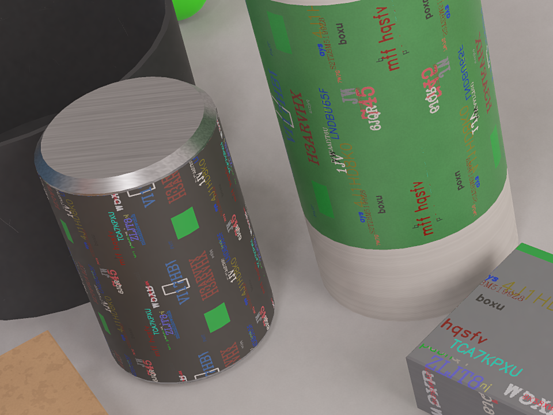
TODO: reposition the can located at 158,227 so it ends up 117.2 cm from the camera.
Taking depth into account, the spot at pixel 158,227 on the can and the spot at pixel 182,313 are 4.4 cm apart.
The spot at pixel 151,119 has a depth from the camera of 56.2 cm.
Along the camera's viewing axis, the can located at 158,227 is 54.9 cm out.
